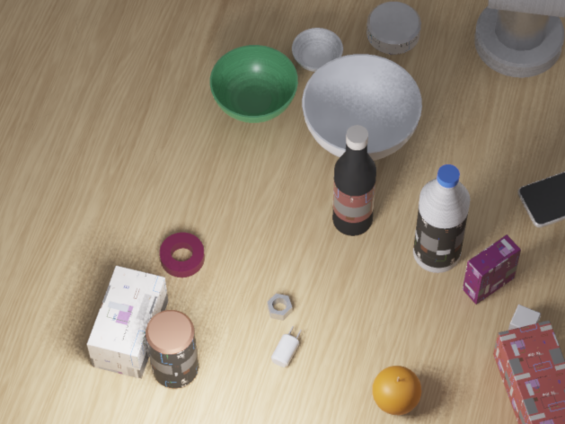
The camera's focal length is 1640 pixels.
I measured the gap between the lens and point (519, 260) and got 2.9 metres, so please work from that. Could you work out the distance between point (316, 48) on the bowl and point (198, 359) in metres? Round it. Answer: 0.7 metres.
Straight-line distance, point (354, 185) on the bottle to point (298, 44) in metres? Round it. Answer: 0.4 metres.
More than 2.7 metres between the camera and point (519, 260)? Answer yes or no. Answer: Yes.
